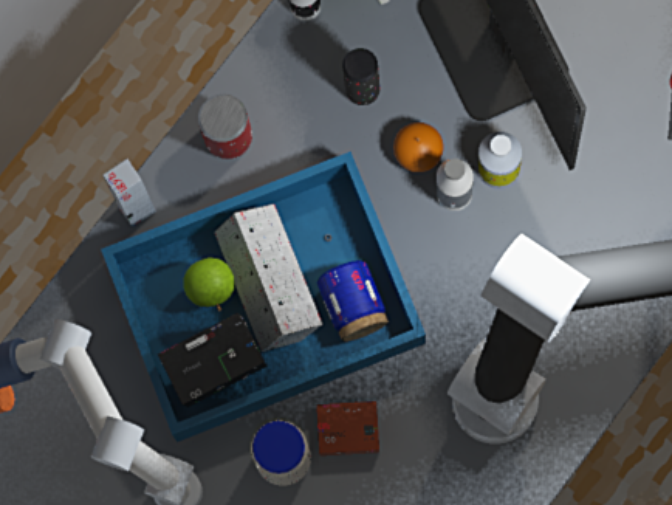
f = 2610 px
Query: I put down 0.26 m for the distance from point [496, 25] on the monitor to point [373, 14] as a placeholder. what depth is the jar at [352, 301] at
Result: 3.84 m
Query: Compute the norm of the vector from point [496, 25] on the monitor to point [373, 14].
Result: 0.2 m
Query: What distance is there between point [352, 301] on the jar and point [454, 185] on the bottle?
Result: 0.23 m
